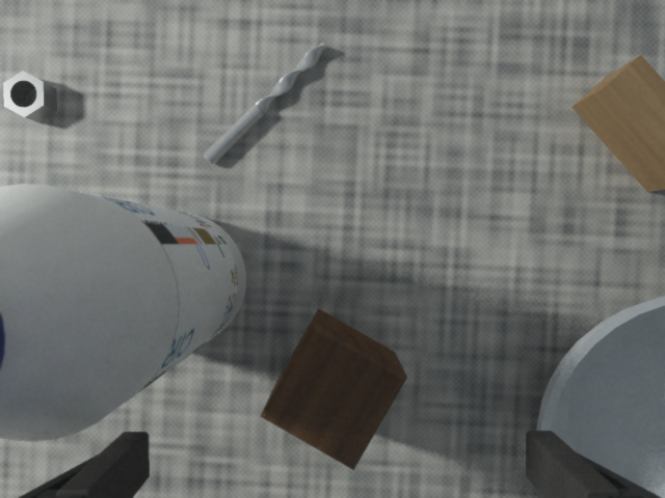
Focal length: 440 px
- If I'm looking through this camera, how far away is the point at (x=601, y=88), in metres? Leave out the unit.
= 0.16
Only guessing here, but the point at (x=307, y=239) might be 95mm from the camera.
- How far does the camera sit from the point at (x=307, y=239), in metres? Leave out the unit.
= 0.181
